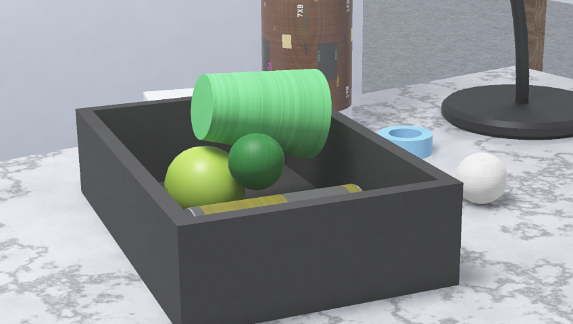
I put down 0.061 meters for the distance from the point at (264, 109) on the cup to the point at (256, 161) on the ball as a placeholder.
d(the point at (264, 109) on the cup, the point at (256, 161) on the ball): 0.047 meters
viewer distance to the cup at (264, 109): 0.813 meters
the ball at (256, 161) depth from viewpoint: 0.789 meters
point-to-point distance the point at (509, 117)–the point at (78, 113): 0.44 meters
